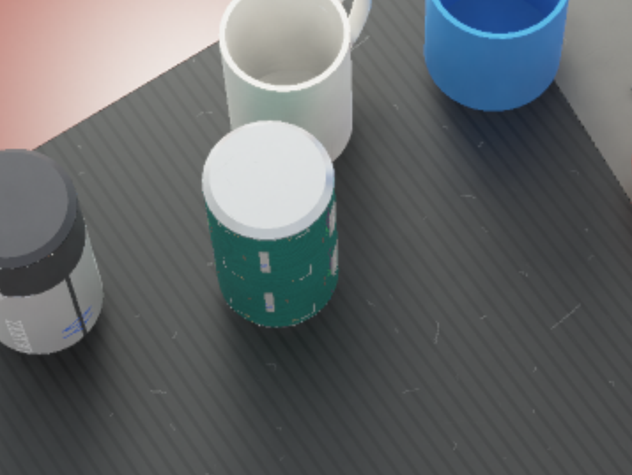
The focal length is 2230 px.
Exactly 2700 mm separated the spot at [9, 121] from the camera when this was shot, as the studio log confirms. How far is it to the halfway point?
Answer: 1350 mm
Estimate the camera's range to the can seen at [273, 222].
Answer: around 1375 mm
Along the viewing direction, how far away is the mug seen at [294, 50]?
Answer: around 1563 mm
